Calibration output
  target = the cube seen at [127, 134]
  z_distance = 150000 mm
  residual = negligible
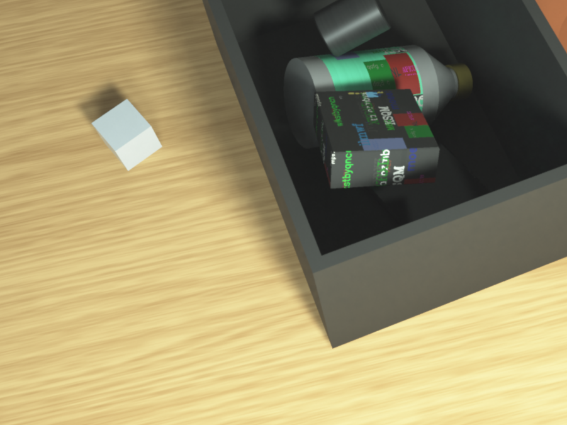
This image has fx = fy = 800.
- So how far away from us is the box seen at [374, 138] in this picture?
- 516 mm
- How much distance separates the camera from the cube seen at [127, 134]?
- I think there's been a mix-up: it looks like 640 mm, not 150000 mm.
